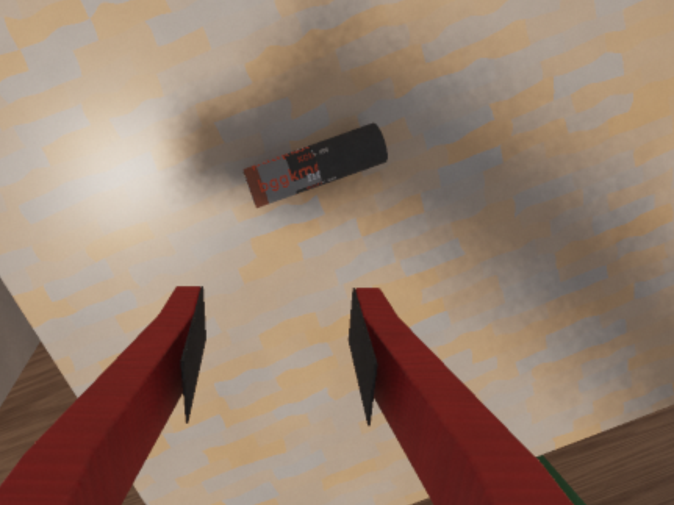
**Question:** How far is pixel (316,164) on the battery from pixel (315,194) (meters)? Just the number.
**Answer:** 0.029

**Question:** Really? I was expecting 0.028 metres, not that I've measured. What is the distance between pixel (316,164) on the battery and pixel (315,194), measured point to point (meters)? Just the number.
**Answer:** 0.029

